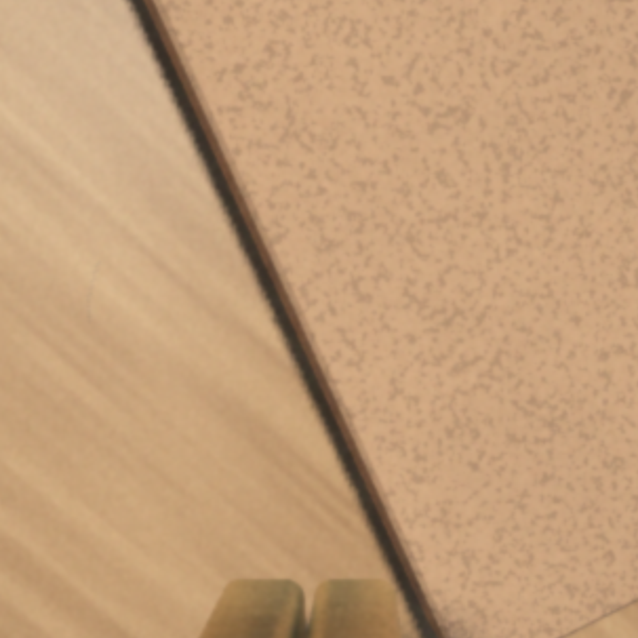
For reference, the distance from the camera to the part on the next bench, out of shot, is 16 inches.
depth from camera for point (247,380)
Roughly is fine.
Around 6 inches.
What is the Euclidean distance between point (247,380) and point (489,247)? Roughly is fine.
Around 2 inches.
